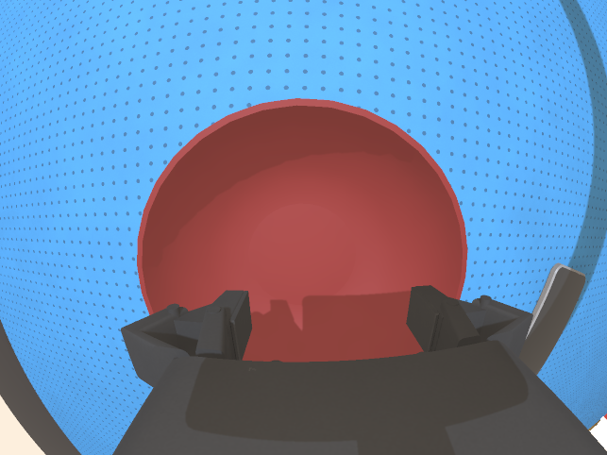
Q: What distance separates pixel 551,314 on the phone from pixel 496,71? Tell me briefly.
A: About 22.7 centimetres.
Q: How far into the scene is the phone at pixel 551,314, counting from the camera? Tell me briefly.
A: Maybe 17.5 centimetres.
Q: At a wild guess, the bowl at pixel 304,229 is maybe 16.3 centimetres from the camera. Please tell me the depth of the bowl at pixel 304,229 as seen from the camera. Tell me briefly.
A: Estimated at 15.5 centimetres.
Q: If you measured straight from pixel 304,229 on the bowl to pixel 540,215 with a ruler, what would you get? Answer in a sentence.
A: My estimate is 19.3 centimetres.
